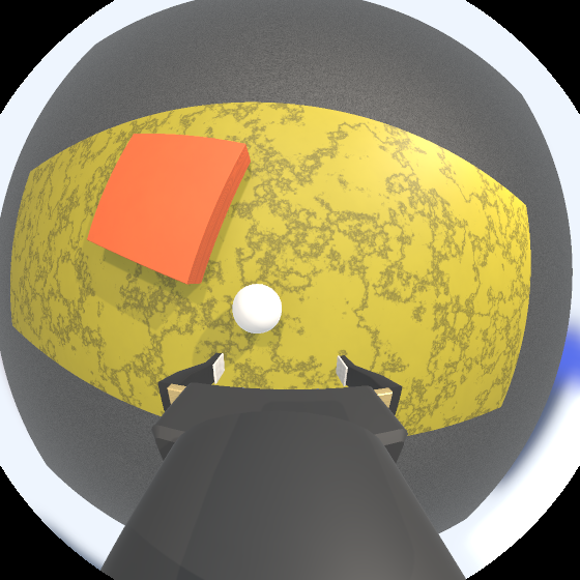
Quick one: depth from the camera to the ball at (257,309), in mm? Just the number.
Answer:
210
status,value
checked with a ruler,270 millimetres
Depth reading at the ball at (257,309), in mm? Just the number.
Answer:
270
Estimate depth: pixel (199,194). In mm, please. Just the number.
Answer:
273
